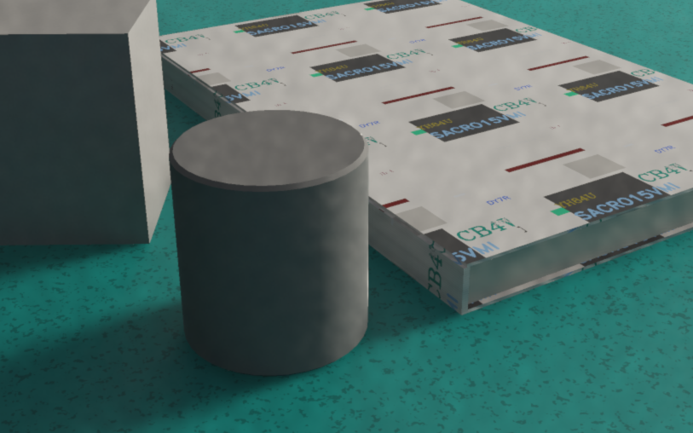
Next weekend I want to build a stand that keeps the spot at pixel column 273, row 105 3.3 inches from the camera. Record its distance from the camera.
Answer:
13.8 inches
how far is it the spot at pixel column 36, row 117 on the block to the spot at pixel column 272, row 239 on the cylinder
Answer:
3.8 inches
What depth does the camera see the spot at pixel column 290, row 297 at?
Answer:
8.8 inches
